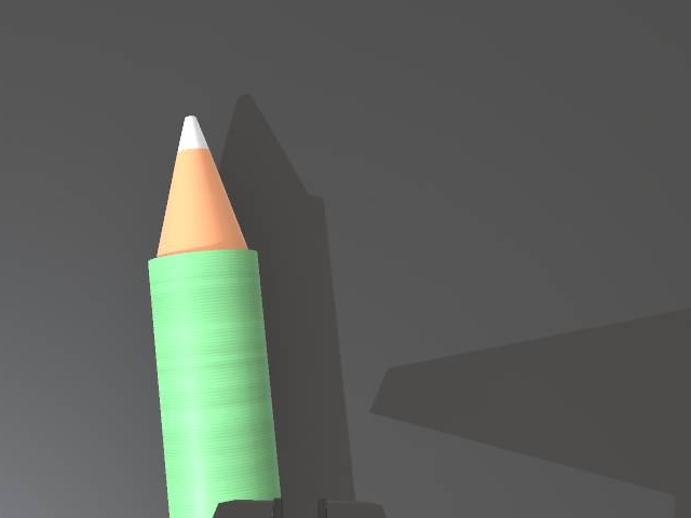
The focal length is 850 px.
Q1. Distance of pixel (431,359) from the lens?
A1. About 13.3cm

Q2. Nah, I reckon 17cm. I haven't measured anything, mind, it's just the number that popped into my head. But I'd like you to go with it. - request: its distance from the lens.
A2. About 13.3cm

